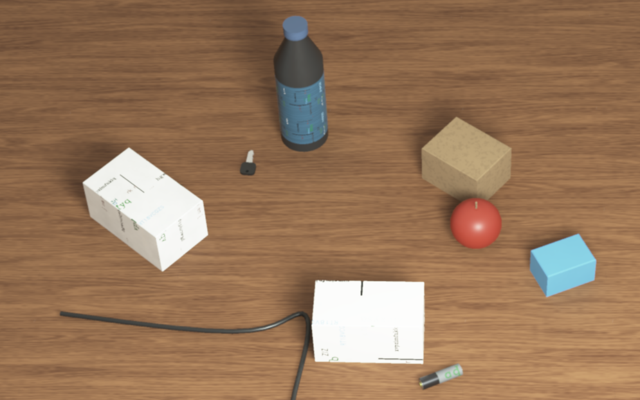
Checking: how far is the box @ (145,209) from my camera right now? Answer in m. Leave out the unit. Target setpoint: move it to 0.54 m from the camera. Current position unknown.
2.25
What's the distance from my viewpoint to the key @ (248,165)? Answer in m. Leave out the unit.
2.37
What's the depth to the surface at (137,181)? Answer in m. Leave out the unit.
2.28
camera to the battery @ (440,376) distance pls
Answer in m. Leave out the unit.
2.13
